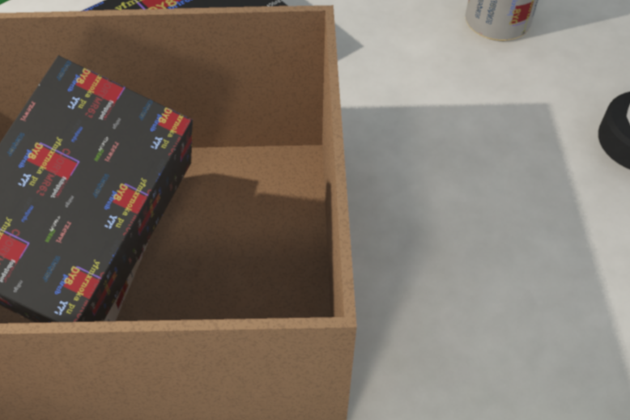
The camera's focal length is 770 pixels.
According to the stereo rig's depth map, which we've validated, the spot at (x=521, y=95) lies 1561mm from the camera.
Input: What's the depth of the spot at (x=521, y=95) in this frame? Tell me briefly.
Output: Depth: 1561mm.
